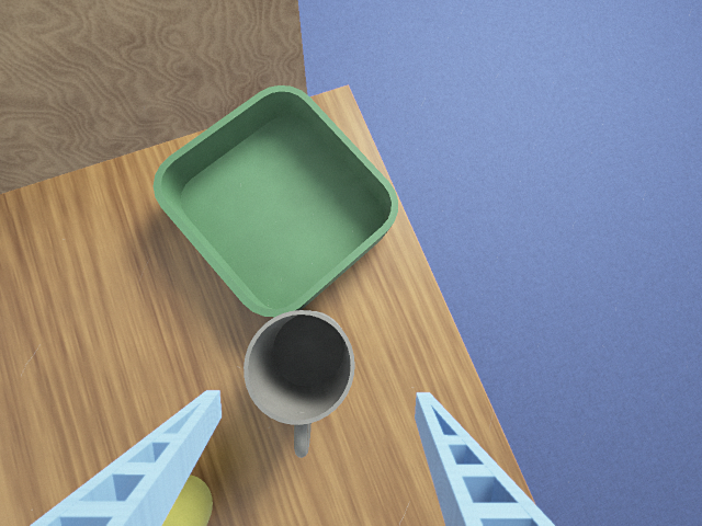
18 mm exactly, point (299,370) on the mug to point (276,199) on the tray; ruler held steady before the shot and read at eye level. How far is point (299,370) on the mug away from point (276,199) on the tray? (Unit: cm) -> 18 mm can't be right. It looks like about 18.3 cm.
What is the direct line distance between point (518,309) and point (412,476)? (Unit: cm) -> 119 cm
